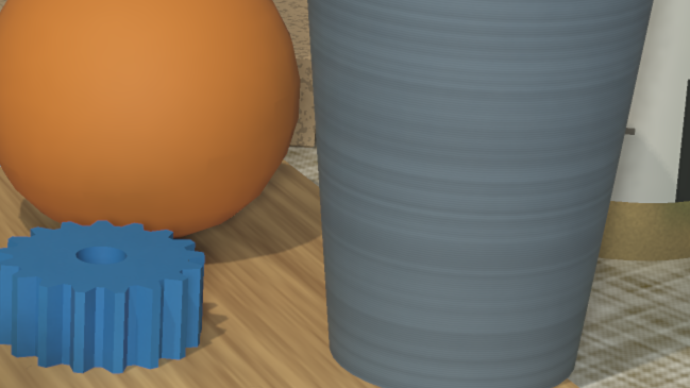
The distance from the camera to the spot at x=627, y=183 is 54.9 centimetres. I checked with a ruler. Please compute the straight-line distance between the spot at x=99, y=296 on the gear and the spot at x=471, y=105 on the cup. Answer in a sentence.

I get 8.8 centimetres.

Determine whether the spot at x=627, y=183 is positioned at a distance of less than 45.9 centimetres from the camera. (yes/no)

No

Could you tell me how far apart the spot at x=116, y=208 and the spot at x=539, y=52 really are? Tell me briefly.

12.5 centimetres

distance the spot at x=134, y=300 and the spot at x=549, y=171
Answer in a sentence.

It comes to 9 centimetres.

